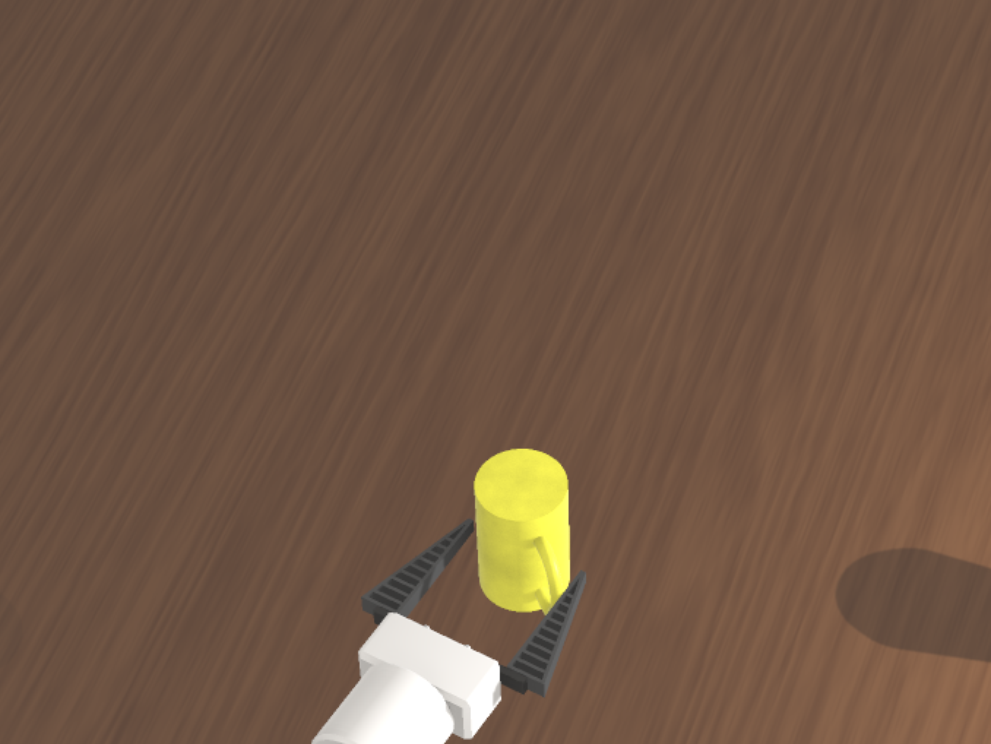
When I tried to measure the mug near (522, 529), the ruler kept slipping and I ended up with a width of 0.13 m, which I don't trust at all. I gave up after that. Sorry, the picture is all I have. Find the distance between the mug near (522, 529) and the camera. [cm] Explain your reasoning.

Real span ≈ 6.5 cm
Opposite edges: (476, 533), (567, 531)
Span in pixels = √((567 − 476)² + (533 − 531)²) = 91 px
Focal length ≈ 3520 px
Depth = focal length × real span ÷ span in pixels = 3520 × 6.5 ÷ 91 = 251.4 cm
